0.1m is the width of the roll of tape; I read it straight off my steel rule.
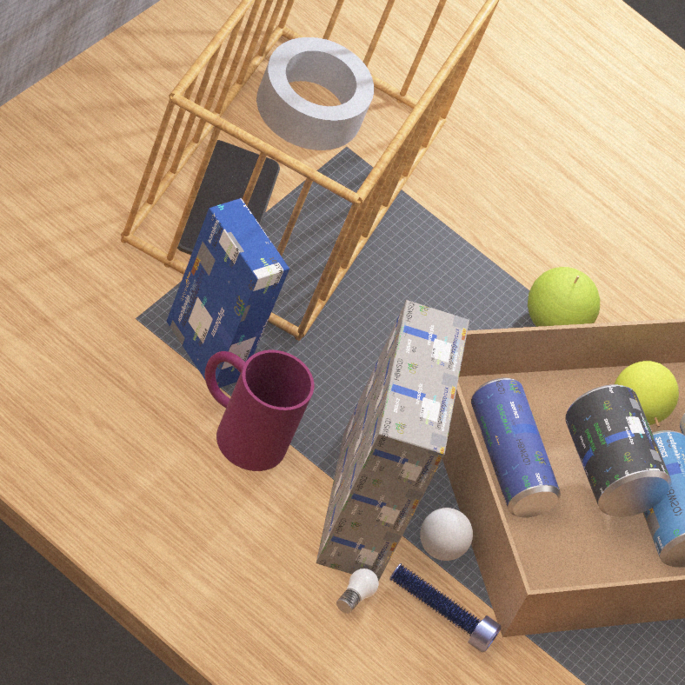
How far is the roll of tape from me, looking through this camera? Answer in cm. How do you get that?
True size = 10.0 cm (from the question)
Edges: (264, 73), (365, 114)
Apparent size = sqrt((365 - 264)**2 + (114 - 73)**2) = 109 px
Focal length ~ 3030 px
Depth = focal length * true size / apparent size = 3030 * 10.0 / 109 = 278.0 cm
